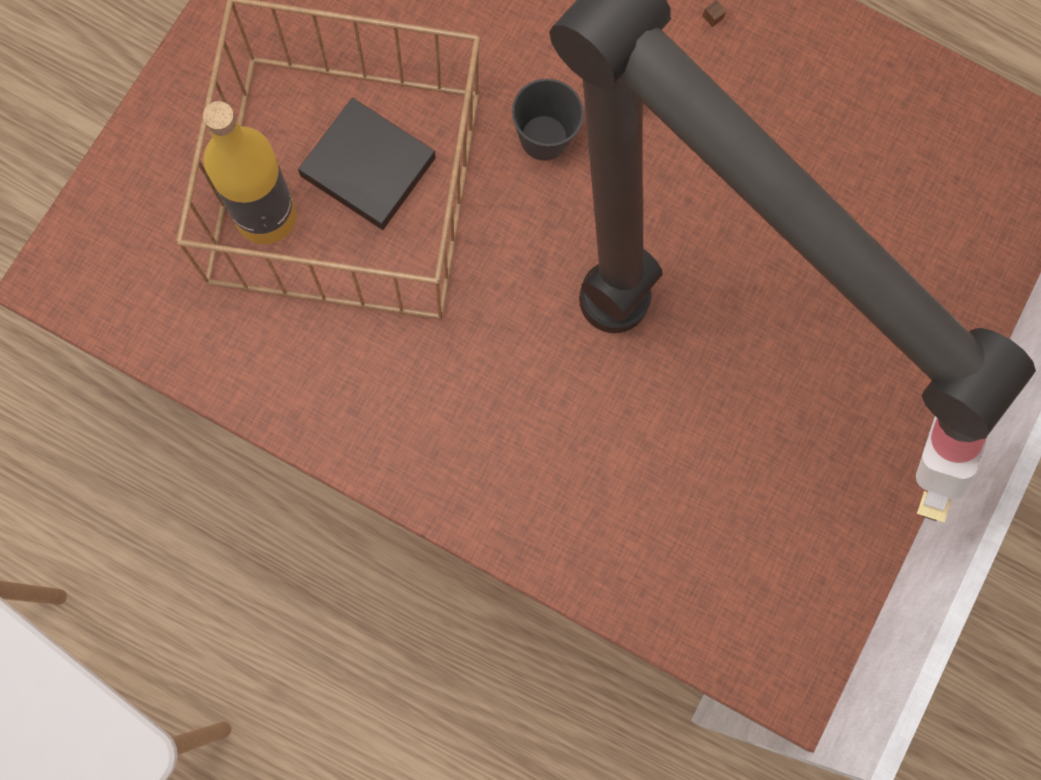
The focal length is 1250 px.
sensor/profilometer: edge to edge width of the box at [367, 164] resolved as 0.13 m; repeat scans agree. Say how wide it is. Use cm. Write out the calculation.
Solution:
Physical size ≈ 13.0 cm (from the question)
No estimate is needed, so the answer is 13.0 cm.
